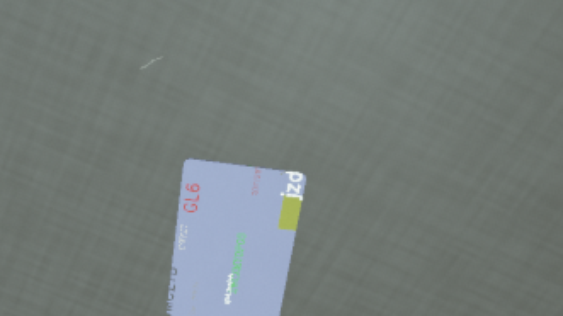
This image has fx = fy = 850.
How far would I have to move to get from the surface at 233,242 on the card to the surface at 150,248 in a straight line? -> 39 mm
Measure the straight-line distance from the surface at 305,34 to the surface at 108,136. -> 95 mm
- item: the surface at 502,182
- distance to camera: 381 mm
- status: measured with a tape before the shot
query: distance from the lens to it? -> 381 mm
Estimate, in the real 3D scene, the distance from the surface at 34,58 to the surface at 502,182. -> 209 mm
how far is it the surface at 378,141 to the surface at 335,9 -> 62 mm
